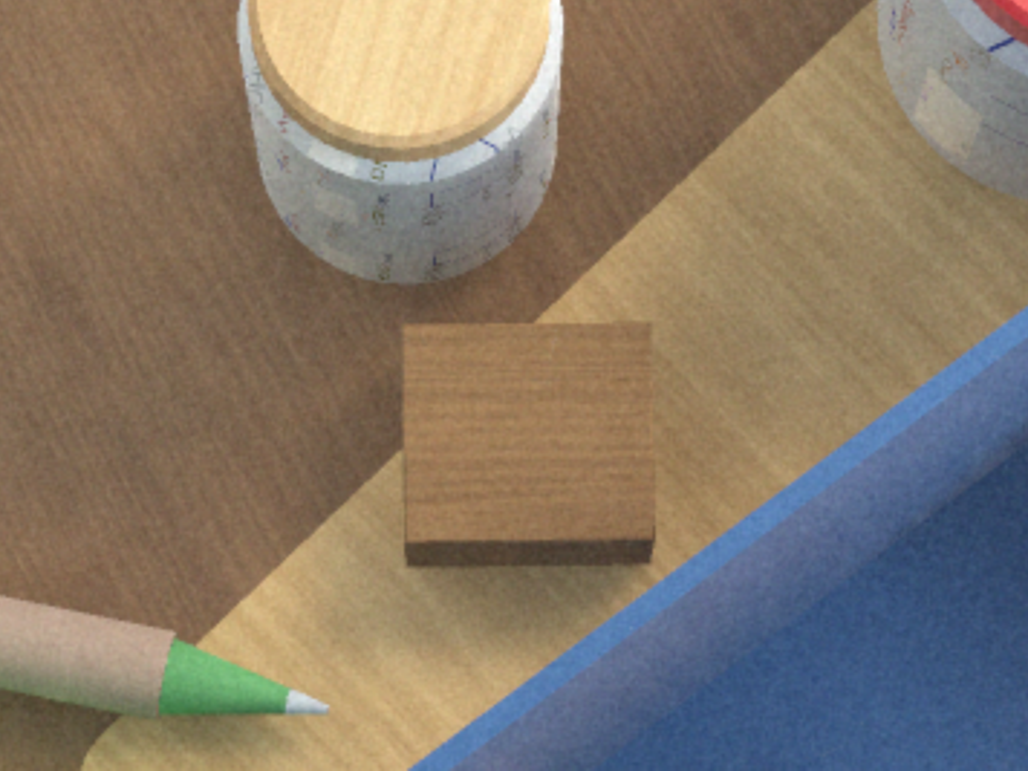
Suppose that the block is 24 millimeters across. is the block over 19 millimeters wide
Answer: yep
